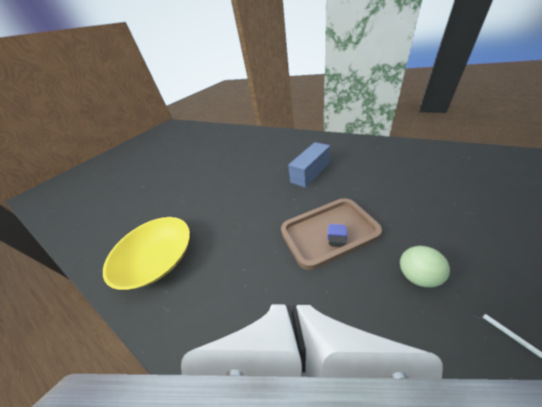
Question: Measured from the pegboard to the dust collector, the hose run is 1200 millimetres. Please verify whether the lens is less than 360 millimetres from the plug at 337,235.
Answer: yes

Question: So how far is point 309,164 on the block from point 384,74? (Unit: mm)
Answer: 1479

